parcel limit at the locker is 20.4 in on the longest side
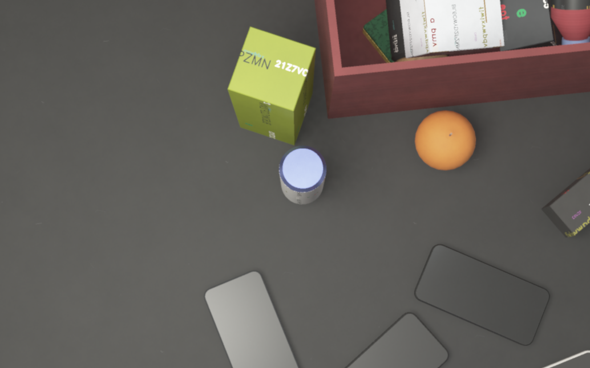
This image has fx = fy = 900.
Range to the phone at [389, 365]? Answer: Maybe 43.4 in.
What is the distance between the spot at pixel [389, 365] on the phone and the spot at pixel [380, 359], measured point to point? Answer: approx 0.5 in
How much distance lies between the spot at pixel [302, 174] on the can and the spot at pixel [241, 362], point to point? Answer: Around 10.2 in, point to point.
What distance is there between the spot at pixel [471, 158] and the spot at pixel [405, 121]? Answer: ~3.8 in
